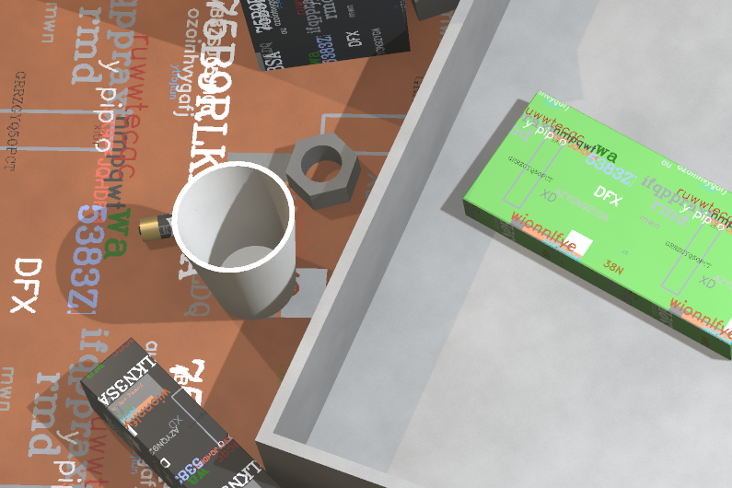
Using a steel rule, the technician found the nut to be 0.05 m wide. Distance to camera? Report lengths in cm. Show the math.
Physical span = 5.0 cm, as given
Edge pixels: (287, 180), (359, 162)
Span in pixels = sqrt((359 - 287)^2 + (180 - 162)^2) = 74 px
Focal length ≈ 3700 px
Depth = focal length * physical span / span in pixels = 3700 * 5.0 / 74 = 250.0 cm
